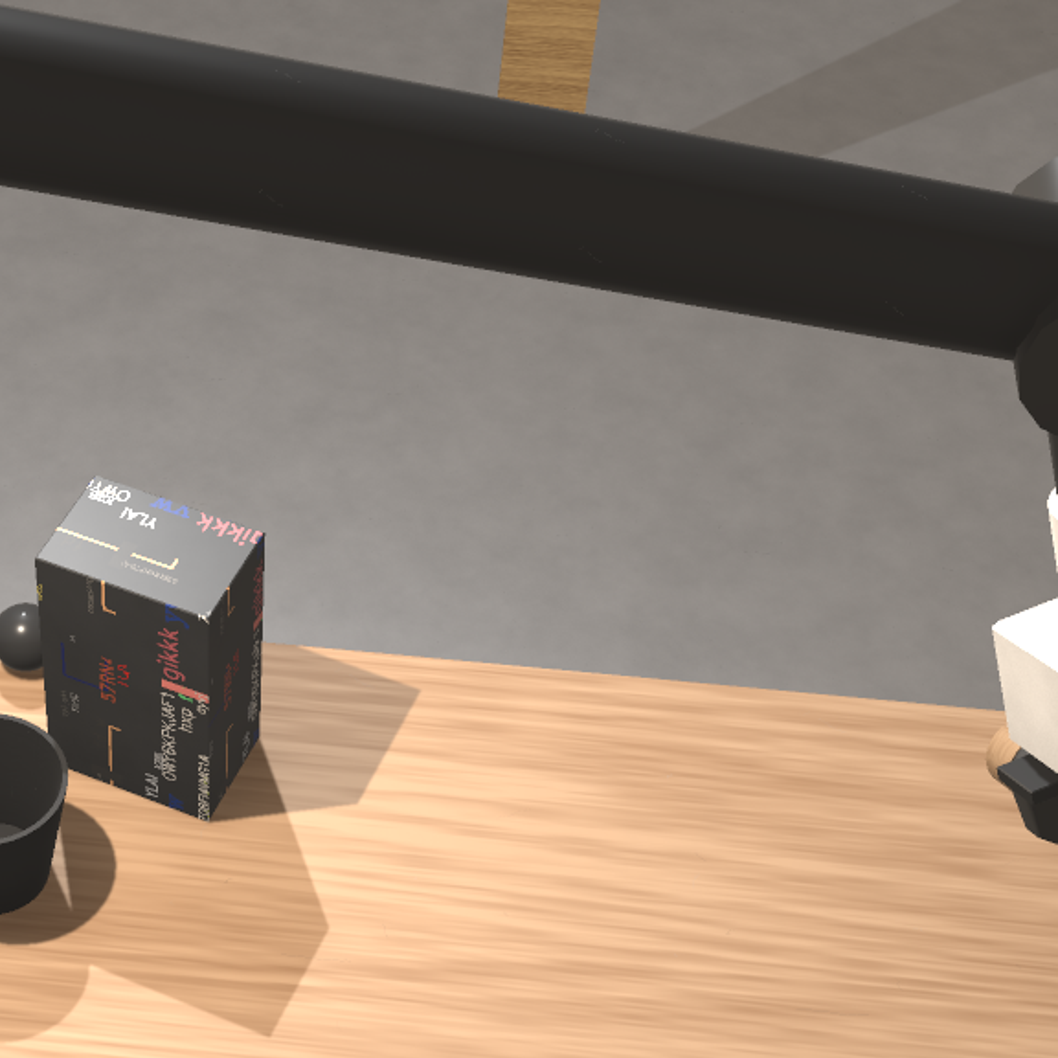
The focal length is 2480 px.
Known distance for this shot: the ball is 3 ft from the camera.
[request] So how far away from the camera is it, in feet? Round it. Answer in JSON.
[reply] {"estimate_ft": 3}
